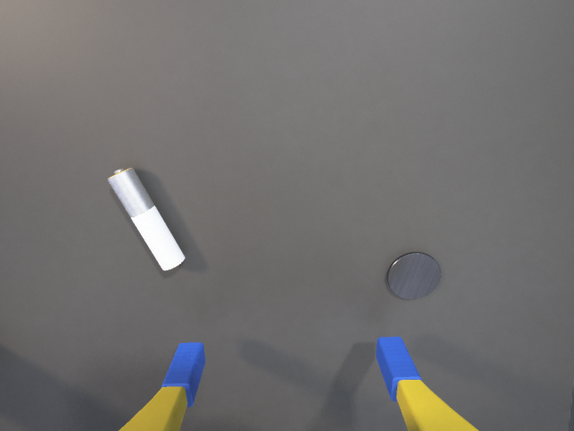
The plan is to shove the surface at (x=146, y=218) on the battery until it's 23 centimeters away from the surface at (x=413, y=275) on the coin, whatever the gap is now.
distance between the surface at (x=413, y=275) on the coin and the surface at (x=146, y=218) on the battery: 12 centimeters
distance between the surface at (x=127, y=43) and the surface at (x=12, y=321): 14 centimeters
